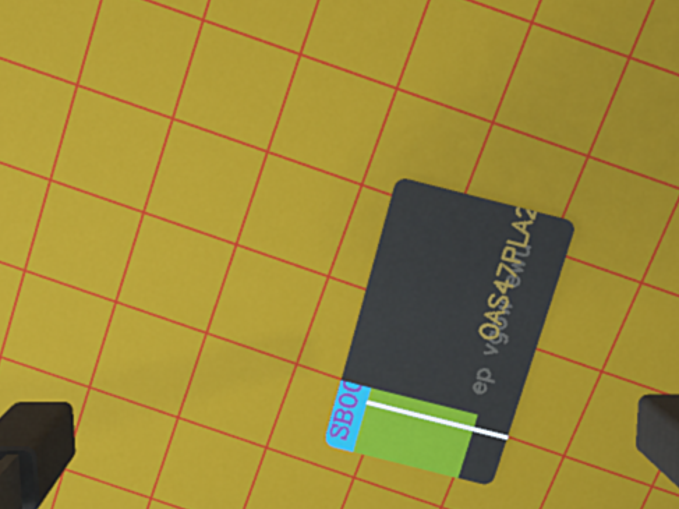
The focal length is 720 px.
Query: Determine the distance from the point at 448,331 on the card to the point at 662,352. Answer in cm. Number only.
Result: 6.5
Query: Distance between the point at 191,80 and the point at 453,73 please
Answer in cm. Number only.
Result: 7.5
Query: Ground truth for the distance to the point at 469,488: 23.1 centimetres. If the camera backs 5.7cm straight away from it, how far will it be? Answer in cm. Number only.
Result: 28.8
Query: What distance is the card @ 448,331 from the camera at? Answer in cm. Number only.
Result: 22
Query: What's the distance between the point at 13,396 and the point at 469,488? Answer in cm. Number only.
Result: 14.6
